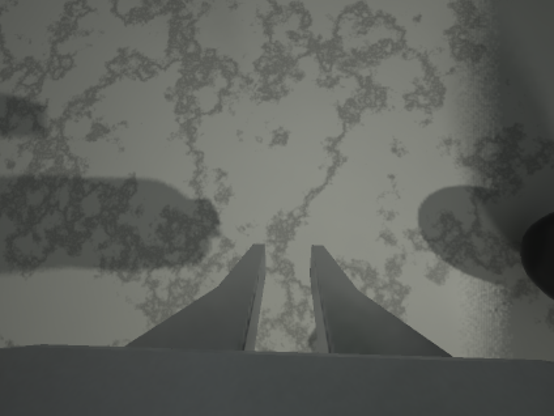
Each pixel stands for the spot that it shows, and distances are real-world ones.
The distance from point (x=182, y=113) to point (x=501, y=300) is 0.25 m.
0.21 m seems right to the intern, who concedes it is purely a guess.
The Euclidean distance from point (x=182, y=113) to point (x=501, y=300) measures 0.25 m.
